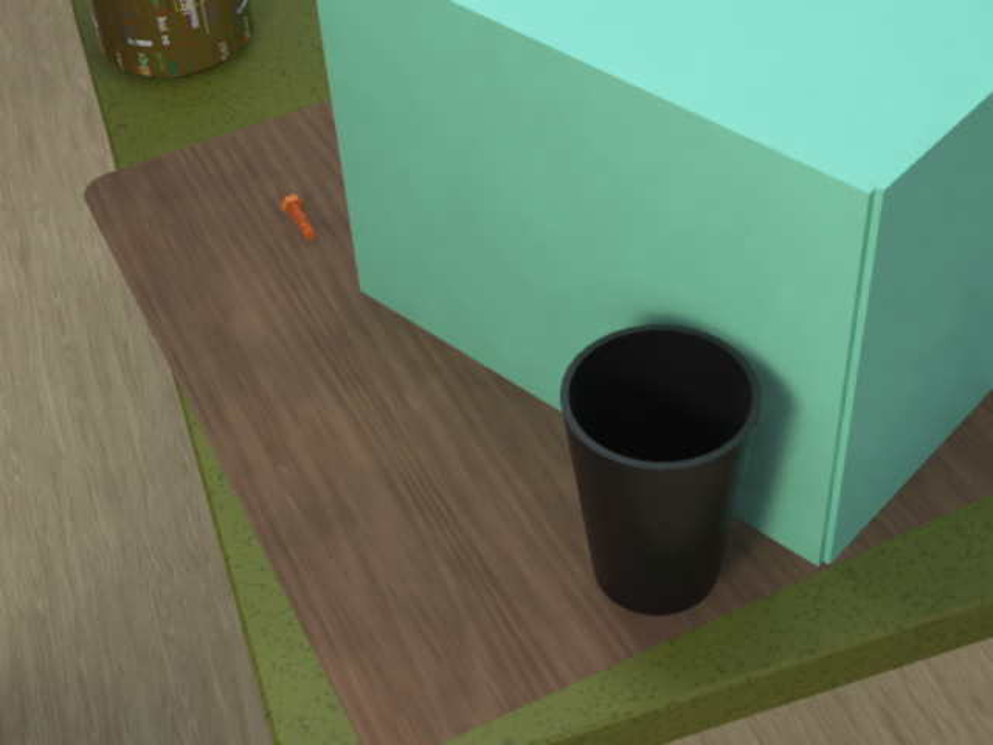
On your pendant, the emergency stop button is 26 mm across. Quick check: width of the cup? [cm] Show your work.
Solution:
Depth: about 59.7 cm
Endpoints: (569, 447), (739, 489)
Size in the image = sqrt((739 - 569)^2 + (489 - 447)^2) = 175 px
Focal length: about 1660 px
Physical size = depth * size in the image / focal length = 59.7 * 175 / 1660 = 6.3 cm
